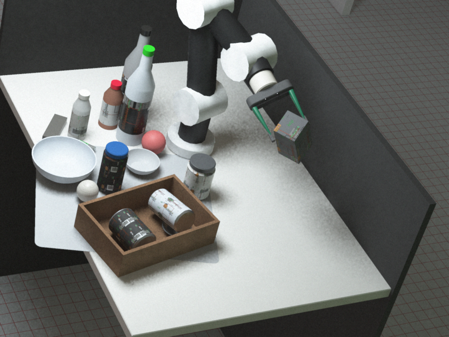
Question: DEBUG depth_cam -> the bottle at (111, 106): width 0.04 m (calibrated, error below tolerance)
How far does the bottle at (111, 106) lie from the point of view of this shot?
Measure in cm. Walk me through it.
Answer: Physical size = 4.0 cm (given)
Endpoints: (101, 102), (121, 106)
Apparent size = sqrt((121 - 101)^2 + (106 - 102)^2) = 20 px
Focal length: about 1320 px
Distance from the camera = focal length * physical size / apparent size = 1320 * 4.0 / 20 = 264.0 cm
